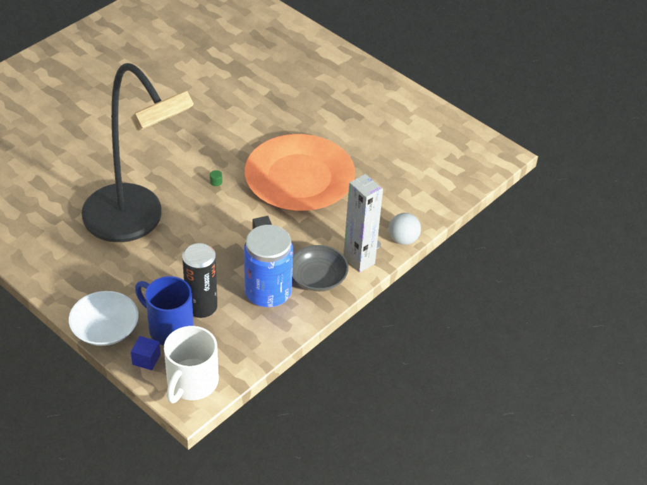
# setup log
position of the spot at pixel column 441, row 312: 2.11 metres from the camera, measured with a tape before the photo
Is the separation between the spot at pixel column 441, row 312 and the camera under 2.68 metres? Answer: Yes
